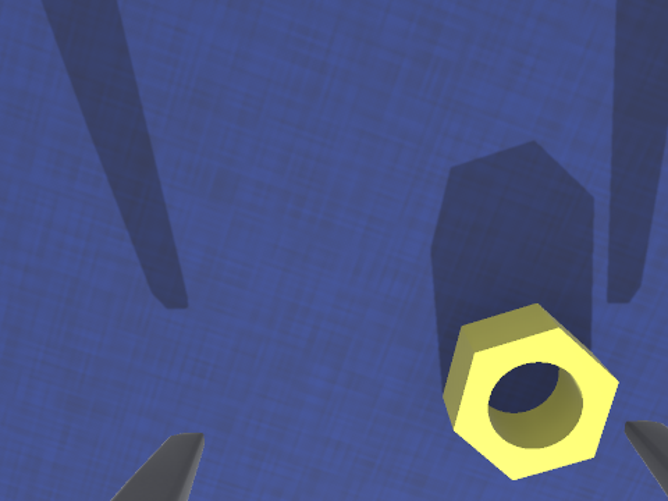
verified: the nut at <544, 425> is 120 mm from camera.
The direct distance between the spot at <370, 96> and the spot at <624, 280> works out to 55 mm.
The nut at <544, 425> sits 120 mm from the camera.
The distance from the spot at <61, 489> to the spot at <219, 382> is 38 mm.
